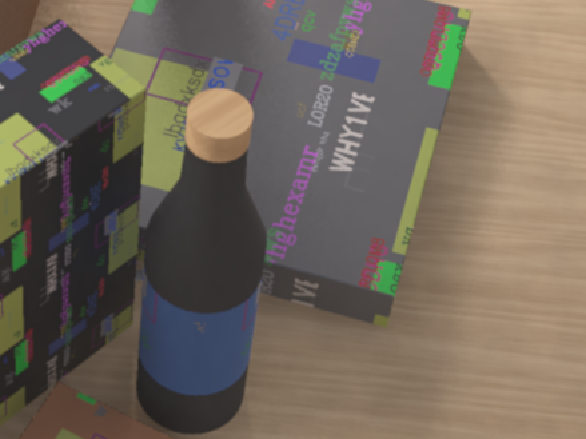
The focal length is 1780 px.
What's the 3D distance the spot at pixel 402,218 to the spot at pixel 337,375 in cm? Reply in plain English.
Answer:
Roughly 10.2 centimetres in a straight line.
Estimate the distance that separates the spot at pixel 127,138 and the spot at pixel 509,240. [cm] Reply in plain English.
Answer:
About 29.9 centimetres, straight-line.
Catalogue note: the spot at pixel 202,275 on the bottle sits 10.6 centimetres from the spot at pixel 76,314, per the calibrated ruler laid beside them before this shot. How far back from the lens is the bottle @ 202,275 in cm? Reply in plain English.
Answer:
The depth is 78.8 centimetres.
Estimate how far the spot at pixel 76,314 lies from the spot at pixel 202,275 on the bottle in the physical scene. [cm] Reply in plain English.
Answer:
That's given as 10.6 centimetres.
